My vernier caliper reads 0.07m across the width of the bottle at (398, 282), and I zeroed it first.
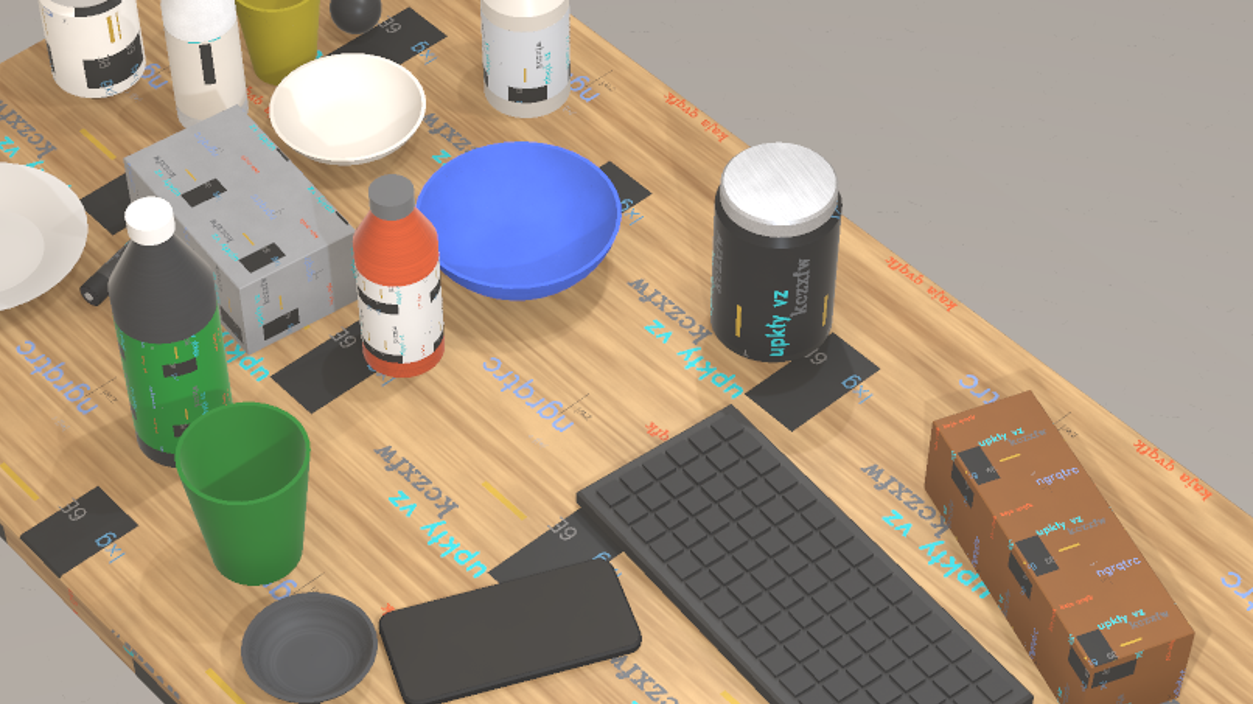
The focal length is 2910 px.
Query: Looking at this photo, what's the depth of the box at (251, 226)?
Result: 2.56m
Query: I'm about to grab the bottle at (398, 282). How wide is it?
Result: 0.07m
